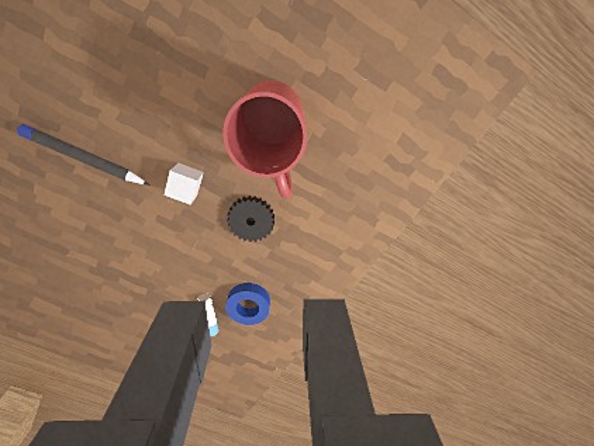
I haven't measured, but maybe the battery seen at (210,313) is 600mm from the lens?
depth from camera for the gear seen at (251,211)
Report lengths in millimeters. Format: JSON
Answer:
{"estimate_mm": 398}
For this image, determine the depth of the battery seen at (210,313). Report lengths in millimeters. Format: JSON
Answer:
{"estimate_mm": 462}
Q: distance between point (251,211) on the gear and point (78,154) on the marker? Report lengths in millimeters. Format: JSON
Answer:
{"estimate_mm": 196}
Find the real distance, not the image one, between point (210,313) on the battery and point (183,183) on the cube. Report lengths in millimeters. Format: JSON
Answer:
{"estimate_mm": 195}
